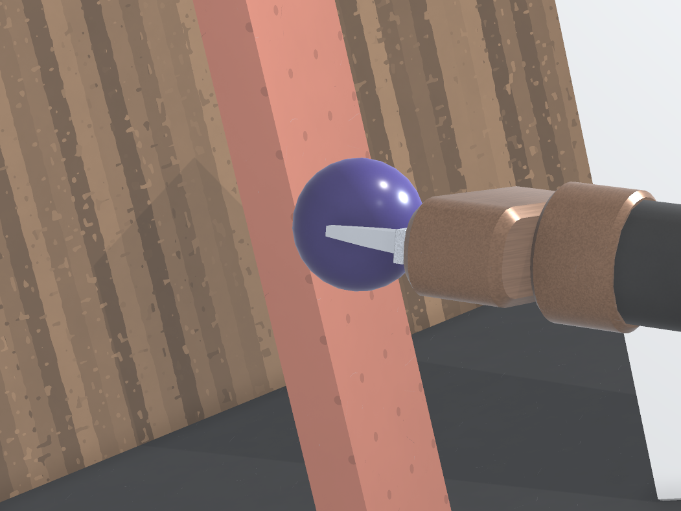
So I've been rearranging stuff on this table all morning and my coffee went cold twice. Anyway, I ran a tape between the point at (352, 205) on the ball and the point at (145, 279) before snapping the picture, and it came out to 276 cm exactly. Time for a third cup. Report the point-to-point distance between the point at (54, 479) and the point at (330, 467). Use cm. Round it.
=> 198
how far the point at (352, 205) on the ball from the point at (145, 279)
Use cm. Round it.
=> 276
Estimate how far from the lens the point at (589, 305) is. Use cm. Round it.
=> 149
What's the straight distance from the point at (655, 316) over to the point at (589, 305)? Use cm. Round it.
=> 3
